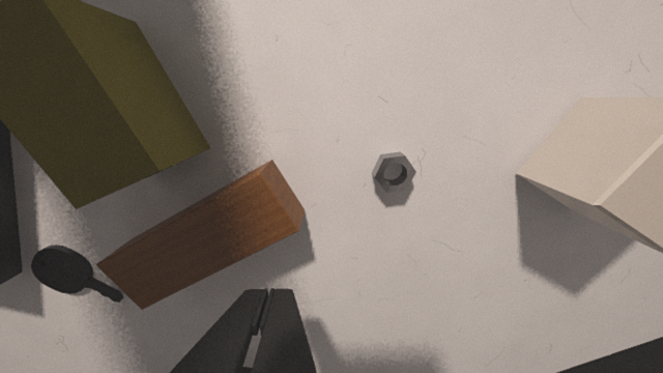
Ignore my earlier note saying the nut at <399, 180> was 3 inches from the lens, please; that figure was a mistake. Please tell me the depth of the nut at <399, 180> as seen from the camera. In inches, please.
Approx. 4.7 inches
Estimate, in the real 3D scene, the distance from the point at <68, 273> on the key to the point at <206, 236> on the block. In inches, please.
Approx. 3.8 inches
